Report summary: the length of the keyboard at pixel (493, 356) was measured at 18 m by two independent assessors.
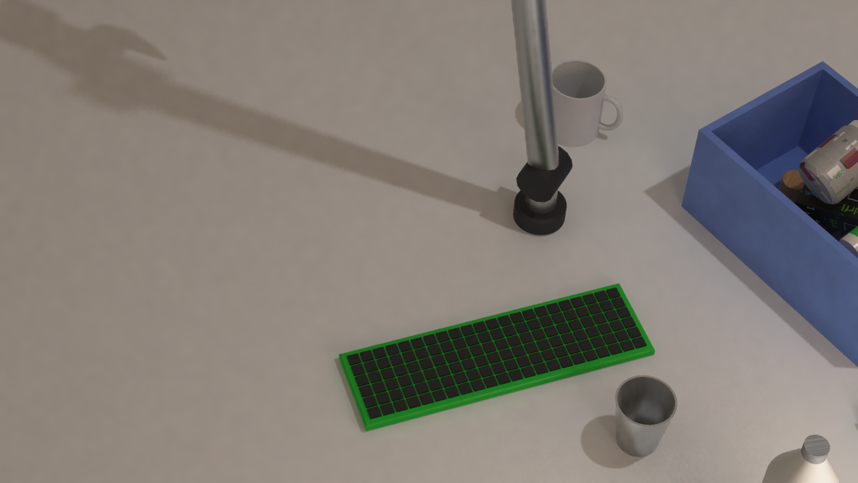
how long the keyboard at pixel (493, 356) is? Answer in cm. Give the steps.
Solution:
18 m can't be right, so I'll go by the picture.
Depth ≈ 226.7 cm
Edges: (352, 393), (637, 316)
Size in pixels = √((637 - 352)² + (393 - 316)²) = 295 px
Focal length ≈ 1590 px
Real size = depth × size in pixels / focal length = 226.7 × 295 / 1590 = 42.1 cm
